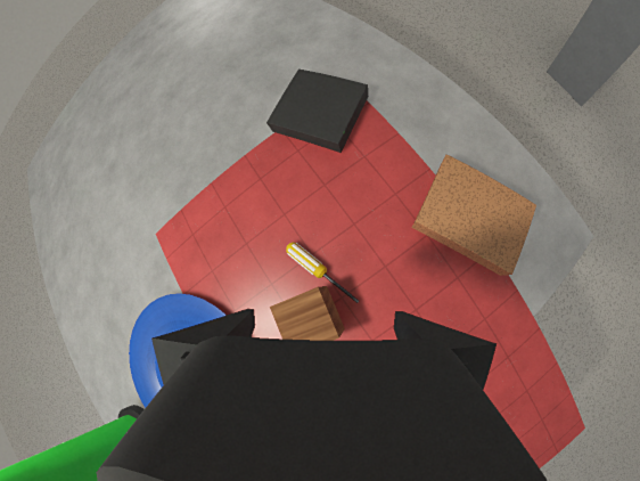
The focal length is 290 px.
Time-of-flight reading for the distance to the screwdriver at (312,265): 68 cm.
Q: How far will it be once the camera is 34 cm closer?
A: It works out to 34 cm.
